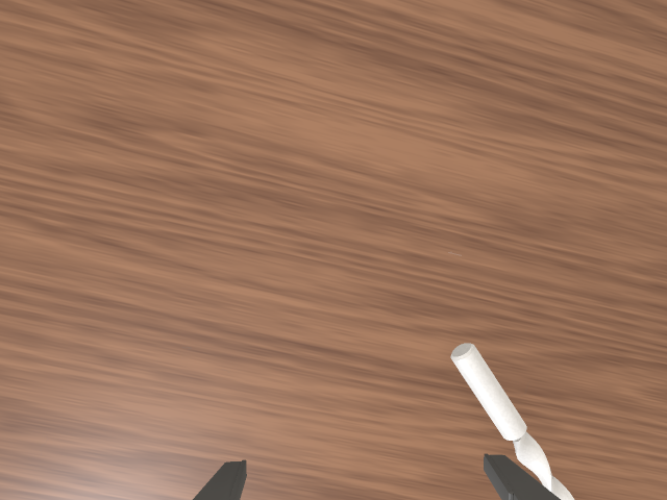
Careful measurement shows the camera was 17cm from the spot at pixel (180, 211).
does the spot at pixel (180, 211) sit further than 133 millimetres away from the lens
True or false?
true

